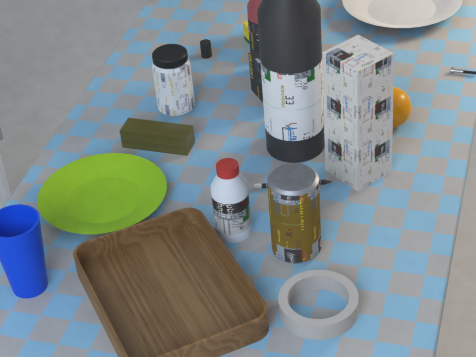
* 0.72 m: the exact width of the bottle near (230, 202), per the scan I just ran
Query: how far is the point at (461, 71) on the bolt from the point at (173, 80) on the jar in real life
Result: 0.47 m
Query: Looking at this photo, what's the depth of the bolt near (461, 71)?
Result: 1.69 m
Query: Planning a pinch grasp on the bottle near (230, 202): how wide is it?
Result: I think there's been a mix-up: it looks like 0.05 m, not 0.72 m.
